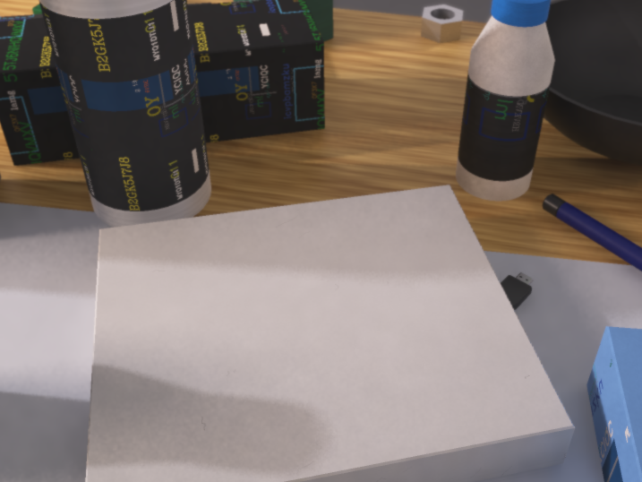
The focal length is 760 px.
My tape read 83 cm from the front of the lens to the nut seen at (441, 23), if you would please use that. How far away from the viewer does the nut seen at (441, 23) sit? 83 cm
